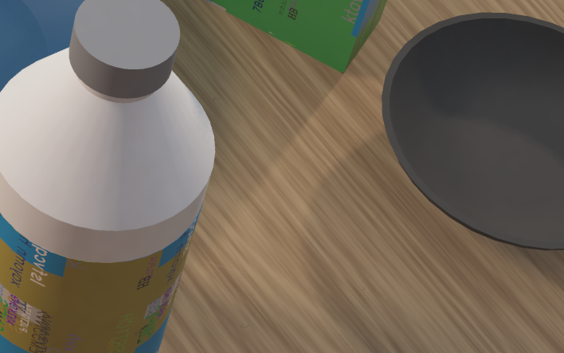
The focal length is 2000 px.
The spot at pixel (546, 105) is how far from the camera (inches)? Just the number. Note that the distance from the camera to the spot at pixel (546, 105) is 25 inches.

25

